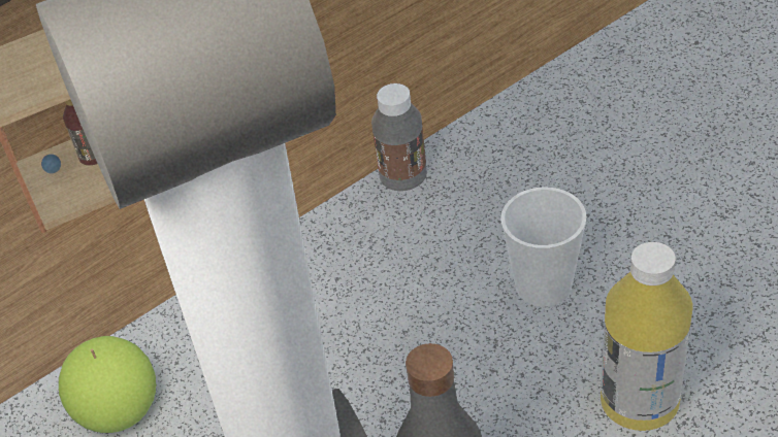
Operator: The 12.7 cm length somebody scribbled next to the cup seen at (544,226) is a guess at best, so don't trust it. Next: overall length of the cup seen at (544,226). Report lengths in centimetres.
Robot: 10.2 cm
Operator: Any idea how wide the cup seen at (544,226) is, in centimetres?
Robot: 6 cm
